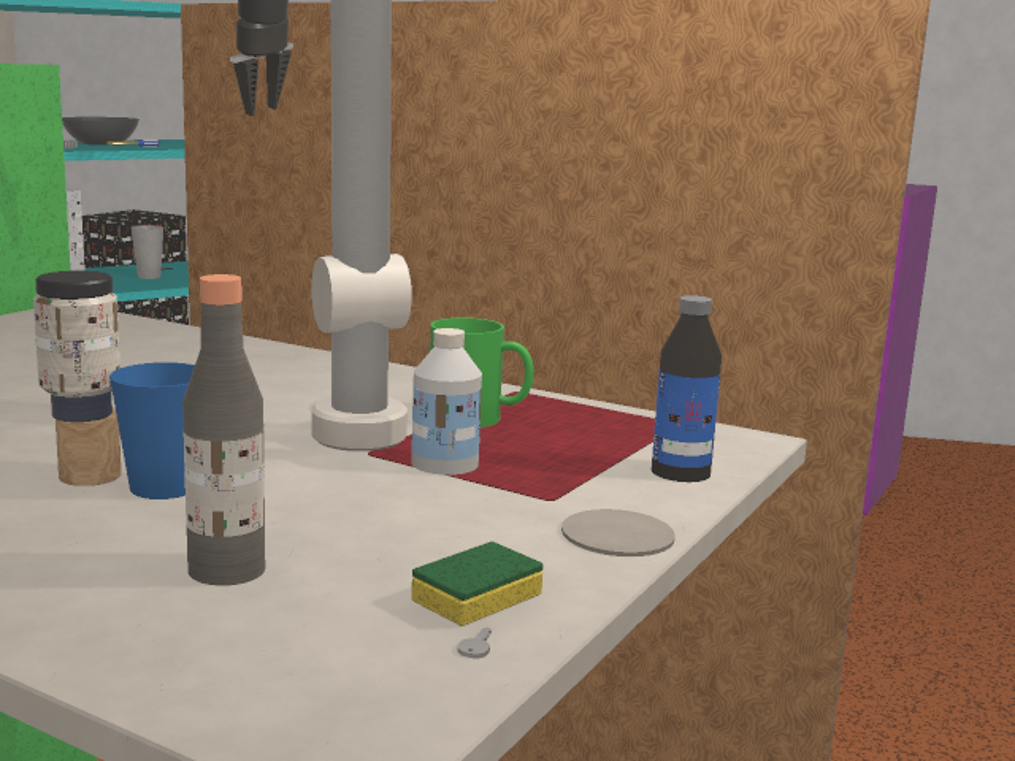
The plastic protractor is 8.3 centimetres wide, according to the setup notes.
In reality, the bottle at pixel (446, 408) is 6.4 centimetres wide.
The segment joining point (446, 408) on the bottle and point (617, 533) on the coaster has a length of 21.5 centimetres.
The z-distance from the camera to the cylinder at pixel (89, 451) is 106.9 centimetres.
